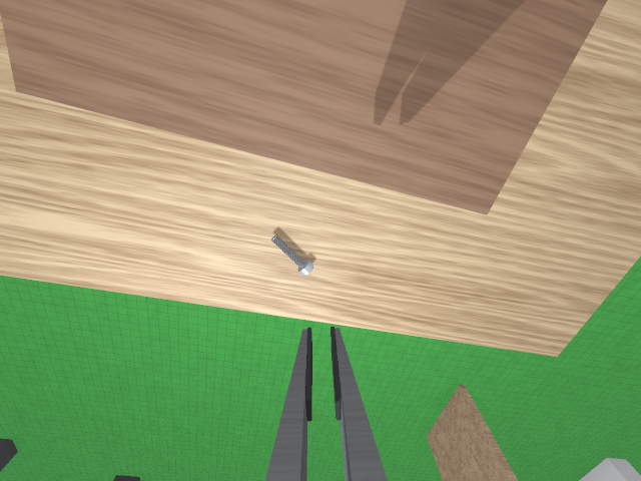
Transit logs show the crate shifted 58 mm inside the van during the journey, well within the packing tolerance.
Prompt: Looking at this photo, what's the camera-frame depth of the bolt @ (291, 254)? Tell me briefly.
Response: It's roughly 252 mm from the lens.

